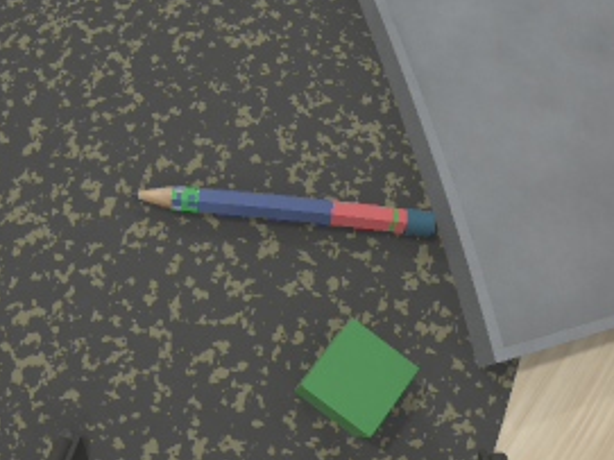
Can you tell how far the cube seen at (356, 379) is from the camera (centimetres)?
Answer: ~18.4 centimetres
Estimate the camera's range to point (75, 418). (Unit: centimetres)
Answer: ~19.5 centimetres
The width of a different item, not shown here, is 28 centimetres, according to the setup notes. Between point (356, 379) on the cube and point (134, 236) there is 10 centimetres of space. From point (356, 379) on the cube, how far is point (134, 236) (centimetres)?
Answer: 10 centimetres
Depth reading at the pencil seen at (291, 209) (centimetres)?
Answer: ~21.5 centimetres
